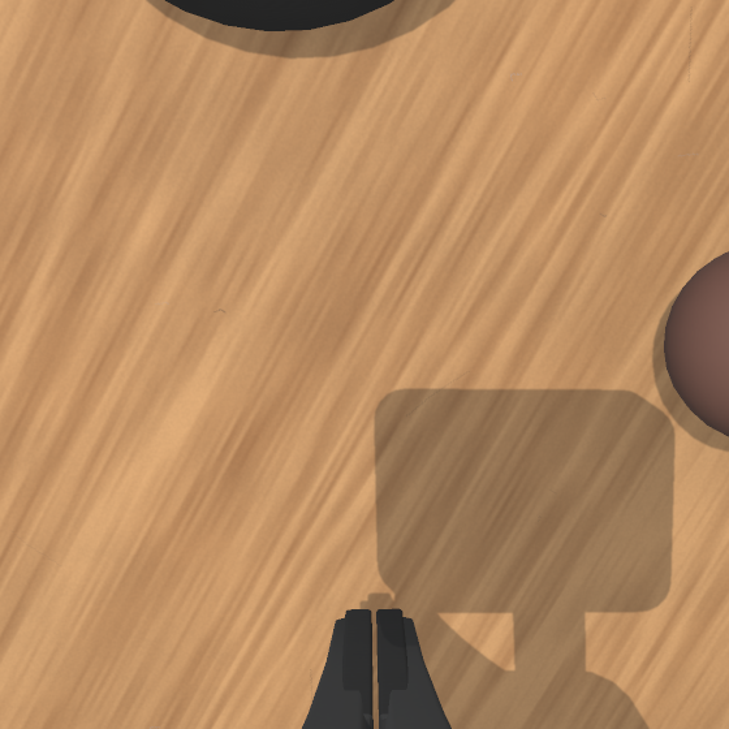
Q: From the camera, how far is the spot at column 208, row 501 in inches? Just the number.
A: 6.7
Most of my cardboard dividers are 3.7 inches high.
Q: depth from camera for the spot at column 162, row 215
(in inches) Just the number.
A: 6.4
